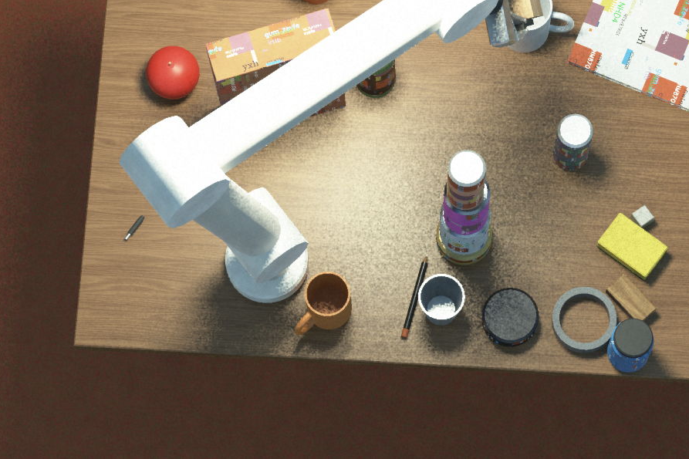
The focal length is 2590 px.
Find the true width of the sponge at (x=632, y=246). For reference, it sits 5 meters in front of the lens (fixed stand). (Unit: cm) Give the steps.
Depth = 500.0 cm (from the question)
Endpoints: (619, 263), (644, 230)
Span in pixels = √((644 - 619)² + (263 - 230)²) = 41 px
Physical span = depth · span in pixels / focal length = 500.0 · 41 / 2590 = 7.9 cm
